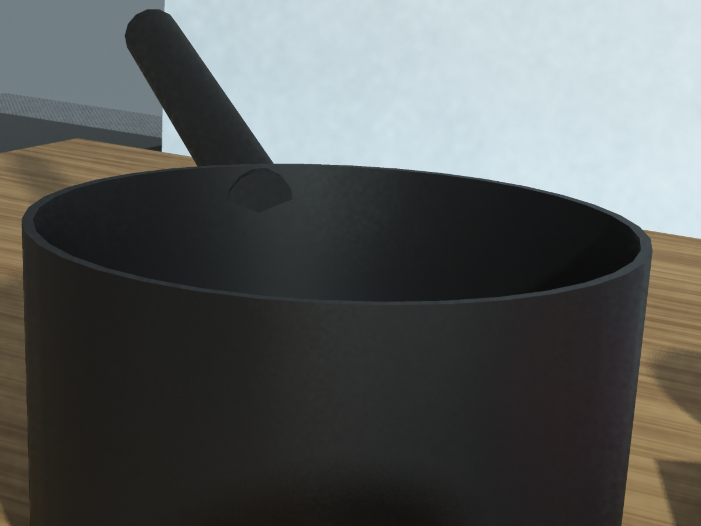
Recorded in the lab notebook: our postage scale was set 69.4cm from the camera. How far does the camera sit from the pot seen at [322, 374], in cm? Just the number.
41.7
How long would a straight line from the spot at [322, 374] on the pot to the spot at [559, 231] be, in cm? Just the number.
14.9
